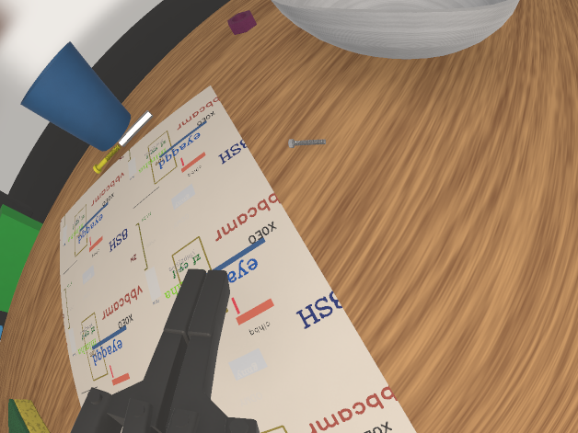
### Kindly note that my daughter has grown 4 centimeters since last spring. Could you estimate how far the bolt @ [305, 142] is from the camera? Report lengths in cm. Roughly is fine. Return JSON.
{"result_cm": 15}

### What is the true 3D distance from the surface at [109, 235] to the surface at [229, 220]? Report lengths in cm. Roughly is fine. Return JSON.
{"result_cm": 11}

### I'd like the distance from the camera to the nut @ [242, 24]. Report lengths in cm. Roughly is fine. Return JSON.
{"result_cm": 22}

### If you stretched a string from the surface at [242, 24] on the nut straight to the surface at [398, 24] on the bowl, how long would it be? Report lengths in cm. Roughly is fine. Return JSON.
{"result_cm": 19}

